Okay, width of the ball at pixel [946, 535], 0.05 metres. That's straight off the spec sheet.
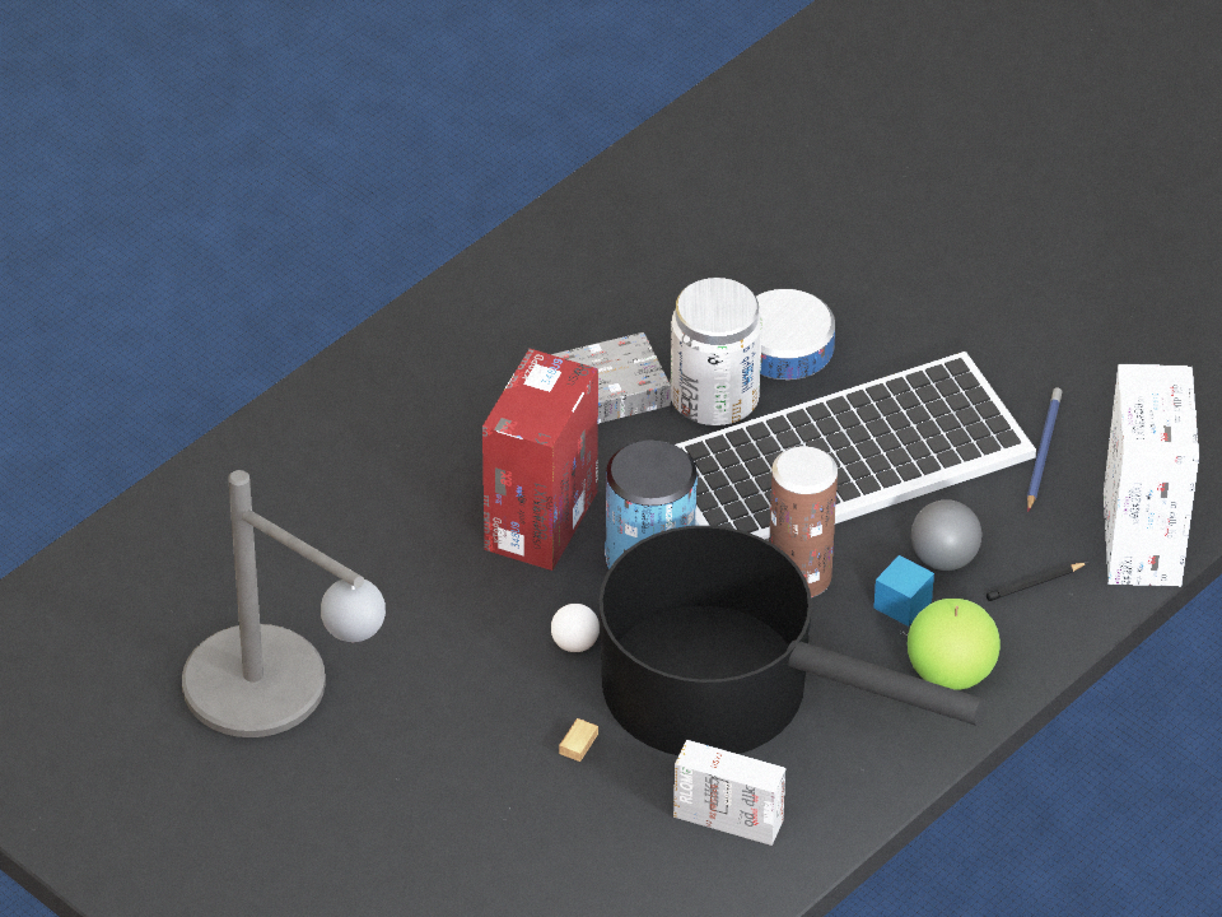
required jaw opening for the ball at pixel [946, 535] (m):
0.05
